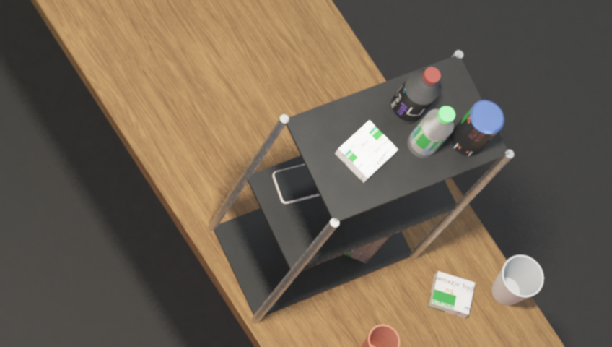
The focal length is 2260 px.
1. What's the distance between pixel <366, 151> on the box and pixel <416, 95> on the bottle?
approximately 0.5 feet
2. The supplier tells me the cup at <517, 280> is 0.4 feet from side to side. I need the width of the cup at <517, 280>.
0.4 feet
